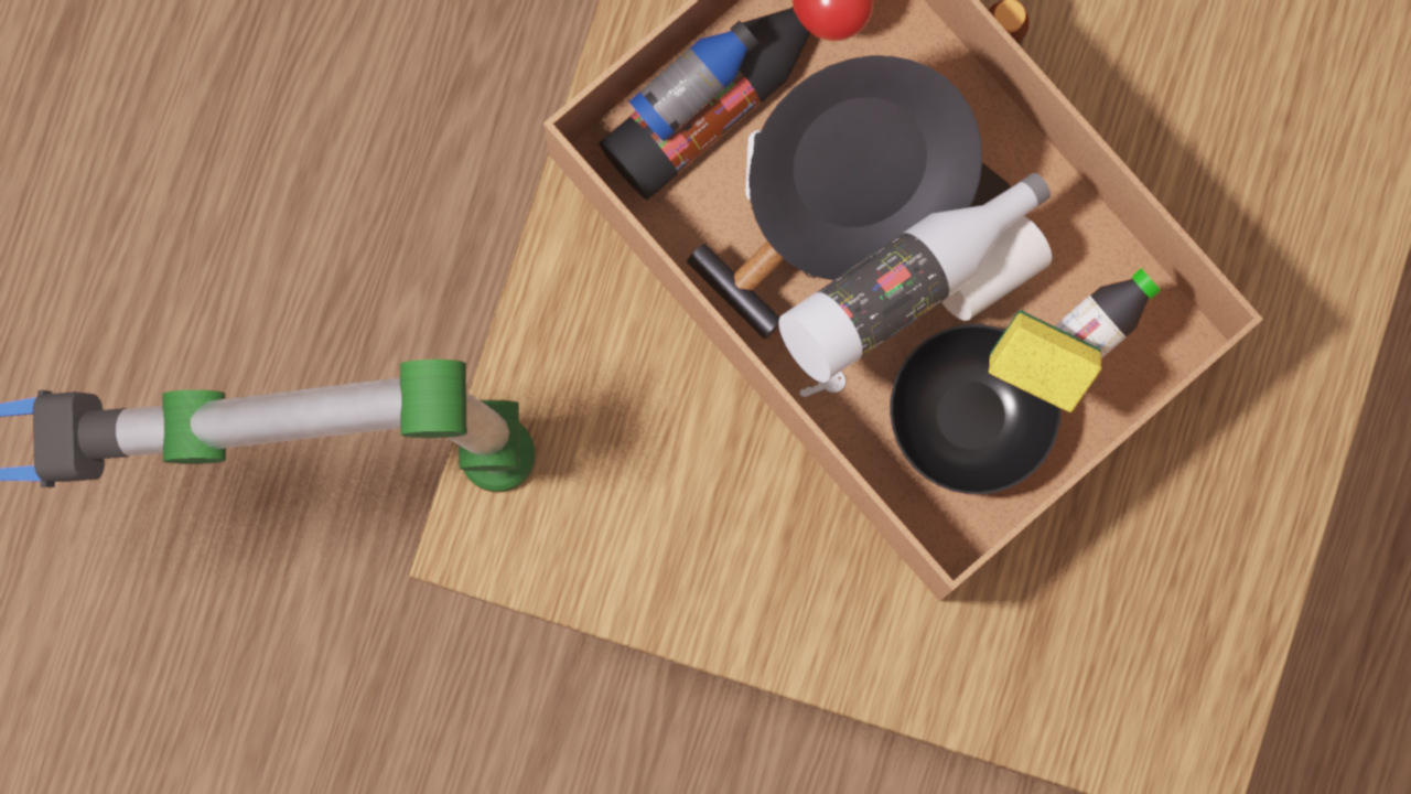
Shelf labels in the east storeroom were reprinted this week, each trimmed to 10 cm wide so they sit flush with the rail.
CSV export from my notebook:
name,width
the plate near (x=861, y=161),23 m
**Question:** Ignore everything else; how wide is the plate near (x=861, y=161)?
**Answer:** Roughly 23 cm. The 23 m figure must have the wrong number or unit.

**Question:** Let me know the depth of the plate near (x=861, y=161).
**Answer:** It's 356 cm away.

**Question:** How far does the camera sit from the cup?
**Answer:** Its depth is about 361 cm.

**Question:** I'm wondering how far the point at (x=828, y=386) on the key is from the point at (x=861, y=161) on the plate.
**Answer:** Straight line: 26 cm.

